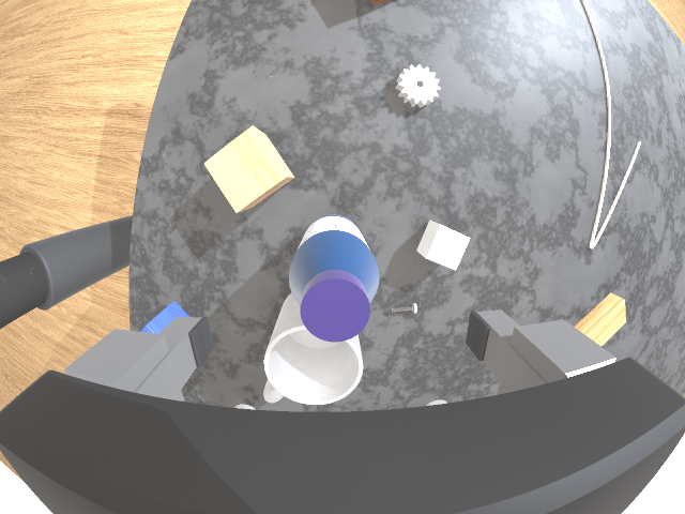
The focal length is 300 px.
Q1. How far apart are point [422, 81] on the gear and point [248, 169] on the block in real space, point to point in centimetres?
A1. 16.1 cm.

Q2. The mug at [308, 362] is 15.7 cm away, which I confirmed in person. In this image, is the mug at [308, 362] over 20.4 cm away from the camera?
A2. Nope.

